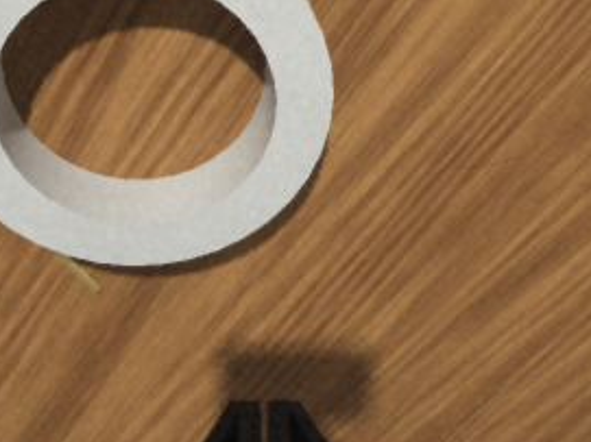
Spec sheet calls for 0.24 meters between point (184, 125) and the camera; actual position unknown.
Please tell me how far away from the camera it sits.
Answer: 0.254 meters.
